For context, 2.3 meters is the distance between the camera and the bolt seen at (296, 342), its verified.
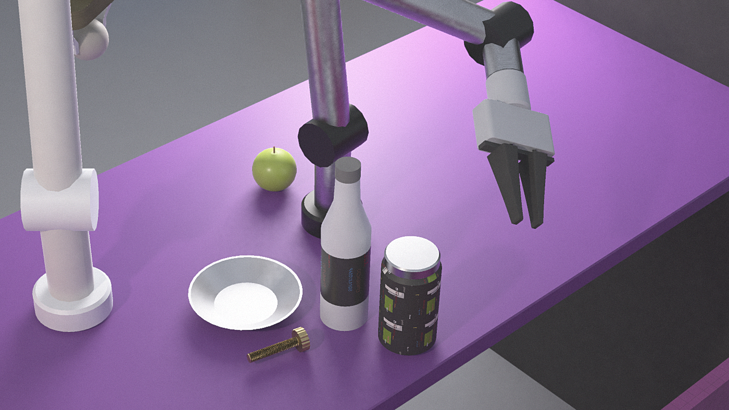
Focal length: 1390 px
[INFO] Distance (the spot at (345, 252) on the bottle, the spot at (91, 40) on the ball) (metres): 0.6
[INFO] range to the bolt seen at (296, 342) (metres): 2.3
